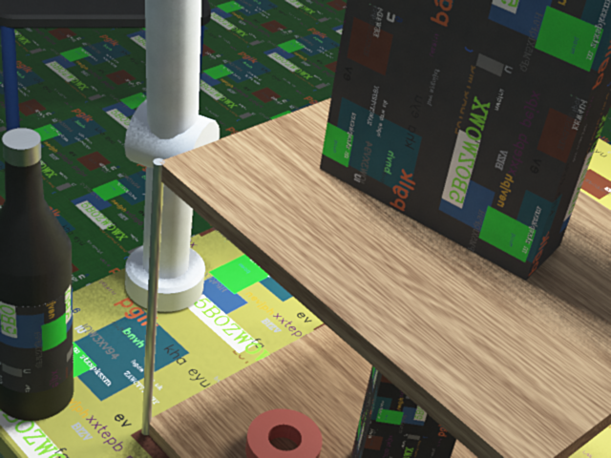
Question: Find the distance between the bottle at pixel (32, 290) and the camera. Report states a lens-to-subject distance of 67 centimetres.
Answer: The camera is 67 centimetres from the bottle at pixel (32, 290).

